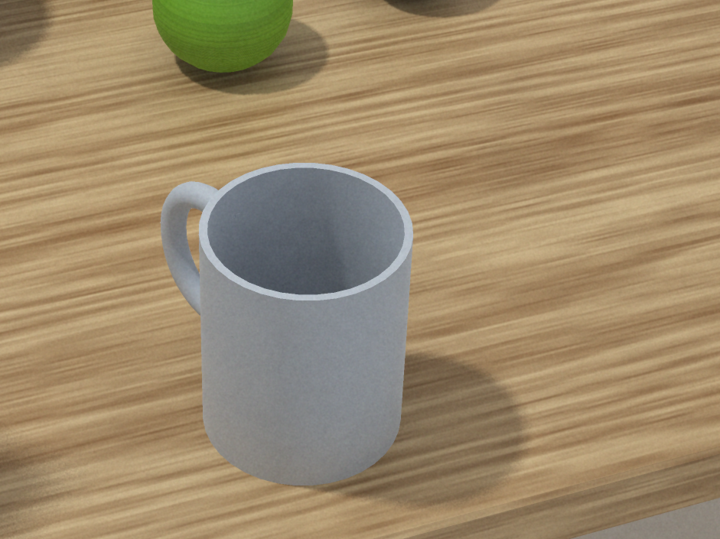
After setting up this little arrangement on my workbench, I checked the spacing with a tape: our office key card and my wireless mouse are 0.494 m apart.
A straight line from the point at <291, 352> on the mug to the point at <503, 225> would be 0.187 m long.
